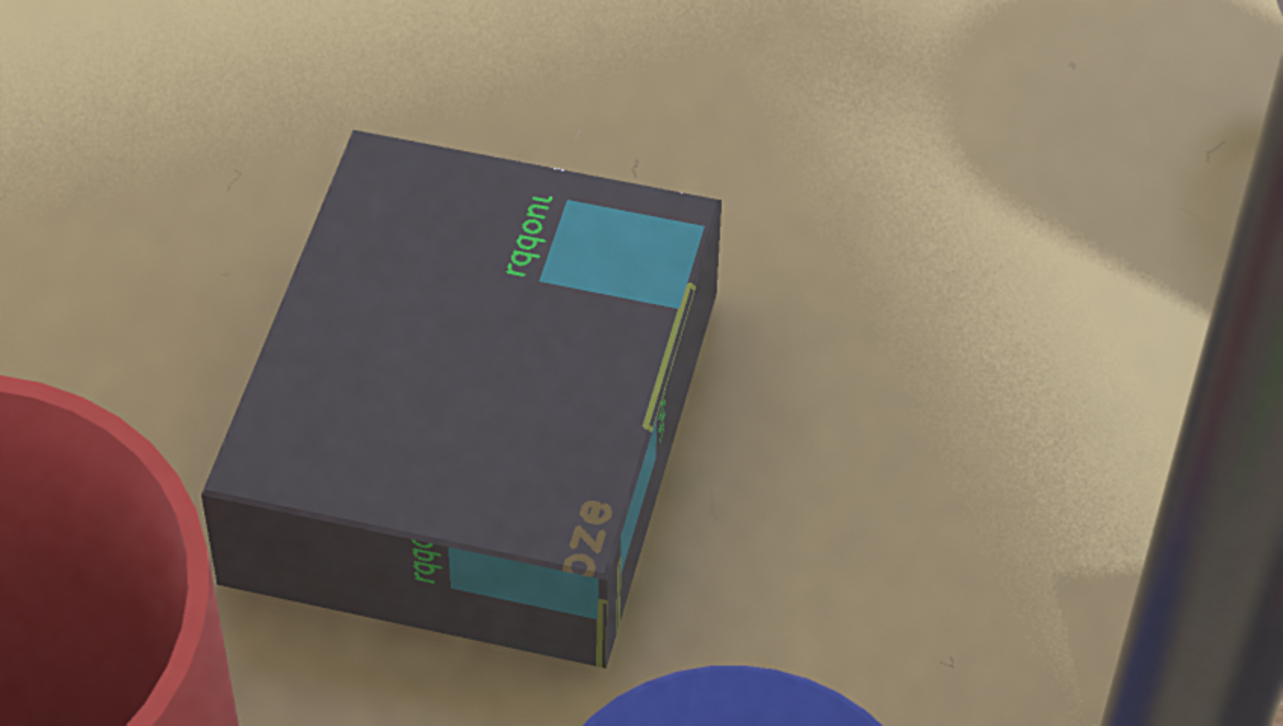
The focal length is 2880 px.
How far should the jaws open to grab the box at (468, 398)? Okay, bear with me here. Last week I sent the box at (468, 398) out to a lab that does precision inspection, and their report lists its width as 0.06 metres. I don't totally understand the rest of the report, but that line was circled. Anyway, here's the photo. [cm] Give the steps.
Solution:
Real size = 6.0 cm, as given
No estimate is needed, so the answer is 6.0 cm.
